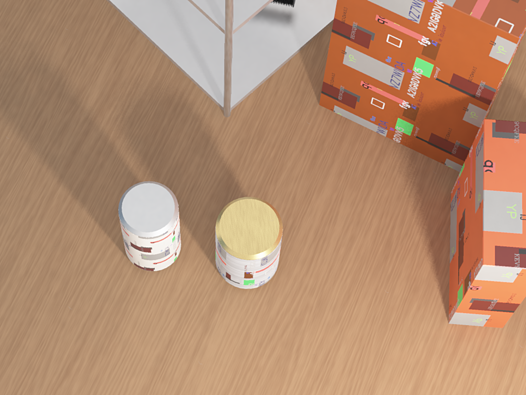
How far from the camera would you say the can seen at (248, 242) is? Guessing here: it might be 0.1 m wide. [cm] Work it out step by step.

True size ≈ 7.1 cm
Endpoints: (216, 242), (280, 243)
Apparent size = √((280 − 216)² + (243 − 242)²) = 64 px
Focal length ≈ 1300 px
Distance = focal length × true size ÷ apparent size = 1300 × 7.1 ÷ 64 = 144.2 cm
